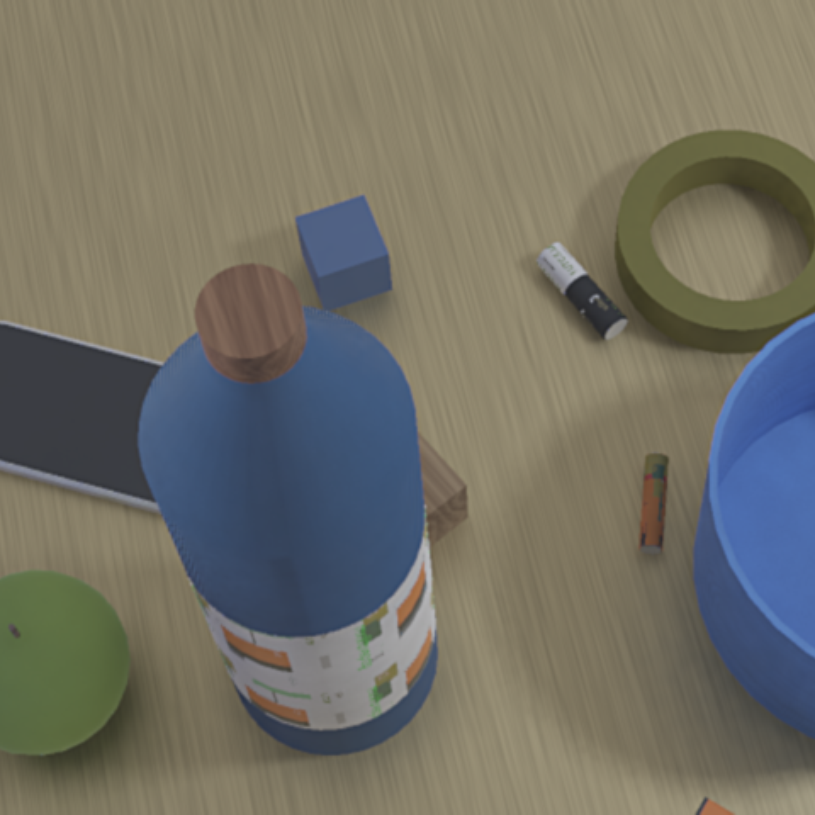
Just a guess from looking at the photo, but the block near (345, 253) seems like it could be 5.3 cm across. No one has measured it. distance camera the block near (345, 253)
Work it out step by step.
Actual size ≈ 3.7 cm
Opposite edges: (306, 266), (383, 240)
Size in the image = sqrt((383 - 306)^2 + (266 - 240)^2) = 81 px
Focal length ≈ 1920 px
Depth = focal length * actual size / size in the image = 1920 * 3.7 / 81 = 87.7 cm
